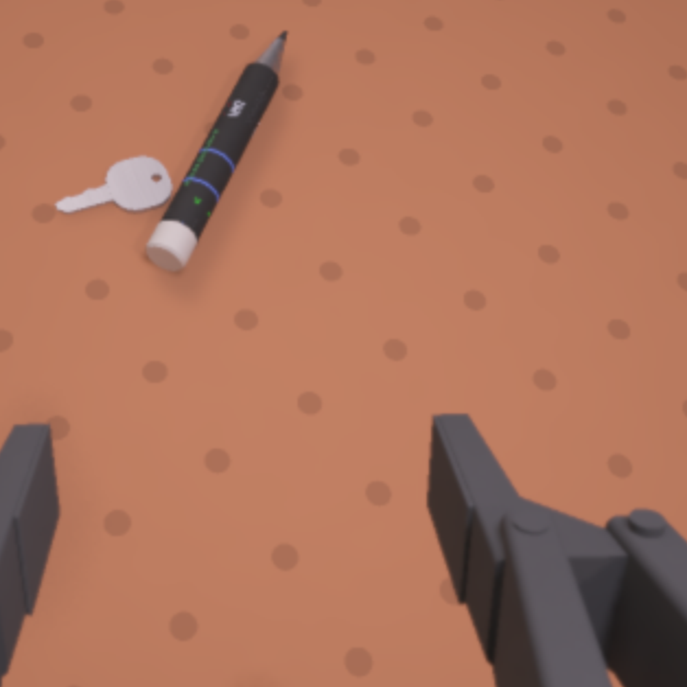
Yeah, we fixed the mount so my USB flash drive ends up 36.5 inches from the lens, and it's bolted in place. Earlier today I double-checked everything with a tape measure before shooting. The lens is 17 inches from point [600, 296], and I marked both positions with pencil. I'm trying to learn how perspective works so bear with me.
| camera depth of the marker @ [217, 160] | 16 inches |
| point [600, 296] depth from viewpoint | 17 inches |
